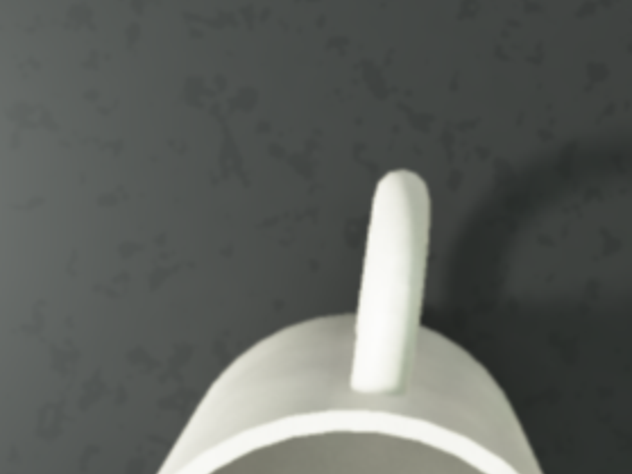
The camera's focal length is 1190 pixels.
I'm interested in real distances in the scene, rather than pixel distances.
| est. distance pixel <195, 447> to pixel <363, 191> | 3.6 in |
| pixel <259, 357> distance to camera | 10.3 in |
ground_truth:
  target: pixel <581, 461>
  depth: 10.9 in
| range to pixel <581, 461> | 10.9 in |
